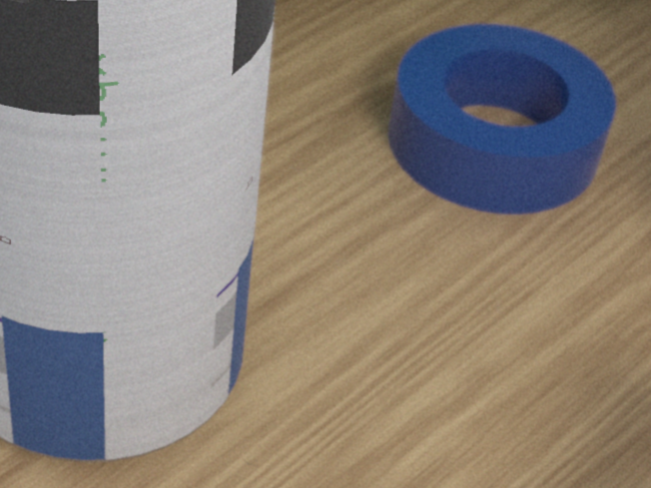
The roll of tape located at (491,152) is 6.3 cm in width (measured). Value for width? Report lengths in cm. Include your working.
Physical size = 6.3 cm (given)
No estimate is needed, so the answer is 6.3 cm.
